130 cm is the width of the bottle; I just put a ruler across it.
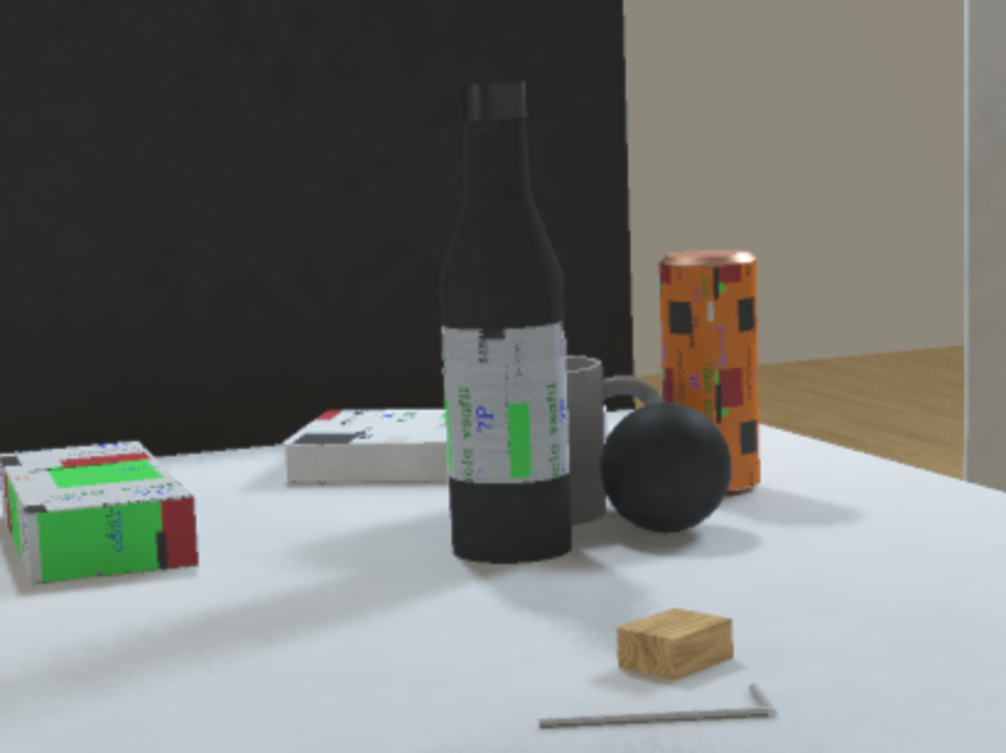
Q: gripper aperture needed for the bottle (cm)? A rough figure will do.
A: Roughly 6 cm. The 130 cm figure must have the wrong number or unit.
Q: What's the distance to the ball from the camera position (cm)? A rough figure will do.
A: roughly 91 cm
